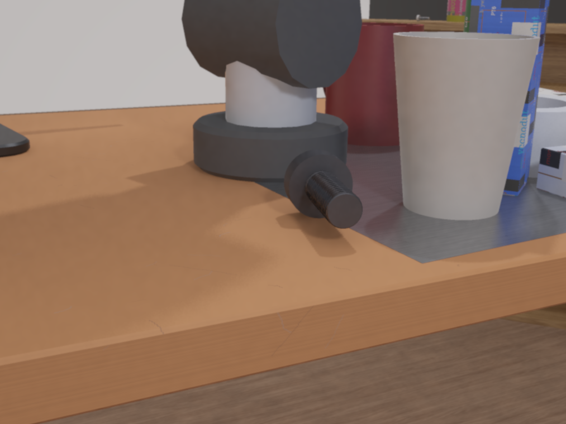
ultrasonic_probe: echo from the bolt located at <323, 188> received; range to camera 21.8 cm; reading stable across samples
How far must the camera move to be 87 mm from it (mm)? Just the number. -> 131
